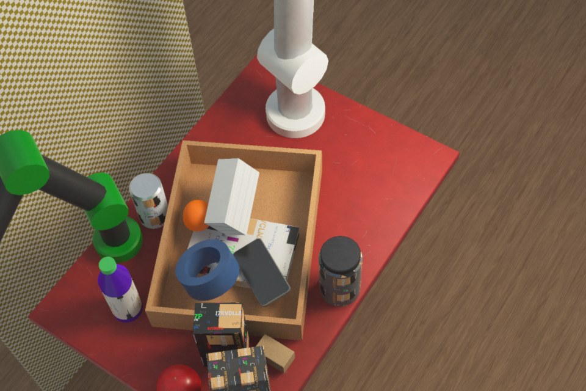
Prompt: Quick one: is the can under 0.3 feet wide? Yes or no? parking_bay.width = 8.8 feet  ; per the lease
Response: yes

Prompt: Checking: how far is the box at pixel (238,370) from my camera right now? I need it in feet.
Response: 5

